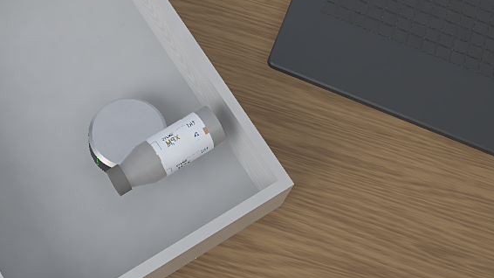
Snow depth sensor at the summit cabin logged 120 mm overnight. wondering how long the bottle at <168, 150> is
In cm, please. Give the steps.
Depth ≈ 80.3 cm
Endpoints: (113, 183), (218, 121)
Size in pixels = √((218 - 113)² + (183 - 121)²) = 122 px
Focal length ≈ 790 px
Real size = depth × size in pixels / focal length = 80.3 × 122 / 790 = 12.4 cm
